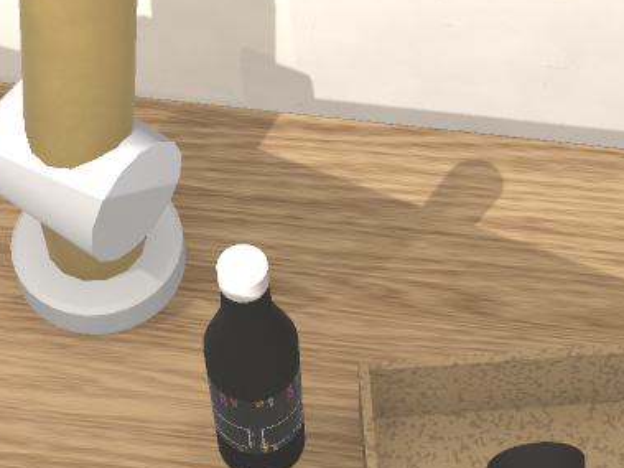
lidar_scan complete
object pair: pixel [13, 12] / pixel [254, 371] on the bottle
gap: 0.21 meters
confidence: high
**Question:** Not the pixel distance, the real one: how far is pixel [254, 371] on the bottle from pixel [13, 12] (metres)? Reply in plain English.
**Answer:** That's given as 0.21 meters.

